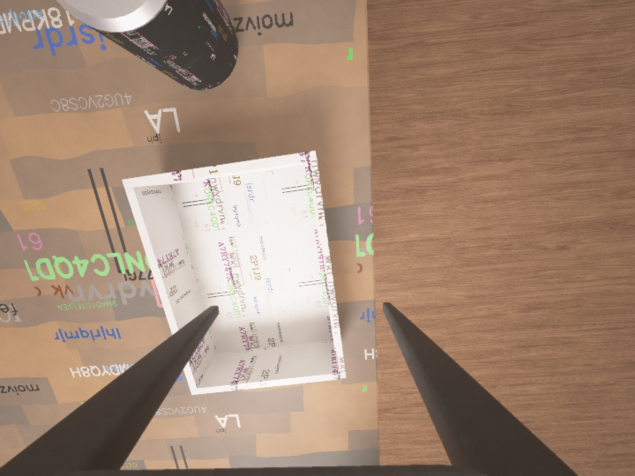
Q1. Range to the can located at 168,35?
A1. 0.151 meters

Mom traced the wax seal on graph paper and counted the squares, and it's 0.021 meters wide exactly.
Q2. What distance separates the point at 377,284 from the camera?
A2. 1.159 meters

